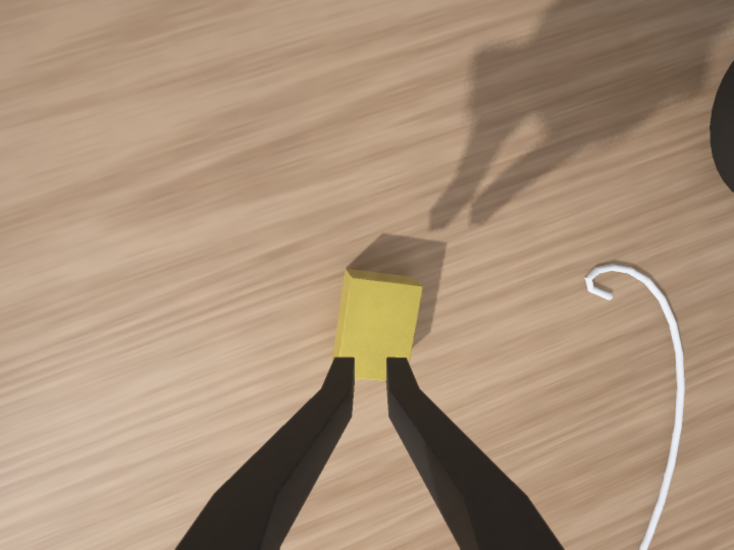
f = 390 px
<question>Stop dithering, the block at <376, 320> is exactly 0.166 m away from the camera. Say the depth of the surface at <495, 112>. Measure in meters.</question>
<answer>0.181 m</answer>
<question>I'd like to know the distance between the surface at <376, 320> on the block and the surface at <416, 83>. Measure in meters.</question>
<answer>0.105 m</answer>
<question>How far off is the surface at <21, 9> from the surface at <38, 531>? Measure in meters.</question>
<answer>0.219 m</answer>
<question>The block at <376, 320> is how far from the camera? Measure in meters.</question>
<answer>0.166 m</answer>
